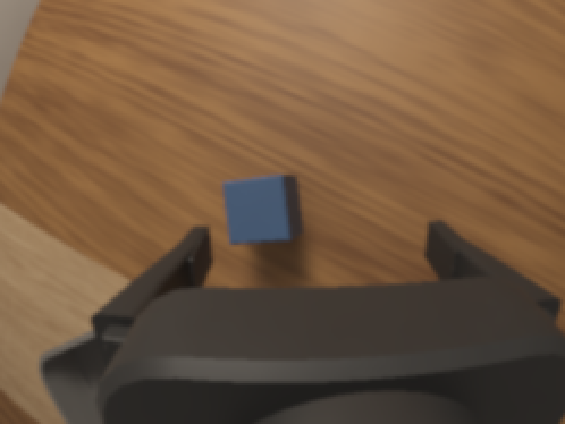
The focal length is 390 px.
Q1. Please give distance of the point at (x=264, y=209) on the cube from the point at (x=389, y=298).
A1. Roughly 176 mm.

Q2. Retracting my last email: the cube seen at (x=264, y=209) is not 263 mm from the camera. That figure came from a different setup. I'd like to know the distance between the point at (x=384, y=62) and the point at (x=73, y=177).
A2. Roughly 292 mm.

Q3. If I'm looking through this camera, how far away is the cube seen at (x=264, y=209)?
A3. Roughly 241 mm.

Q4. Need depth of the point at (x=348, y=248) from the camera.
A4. Roughly 270 mm.

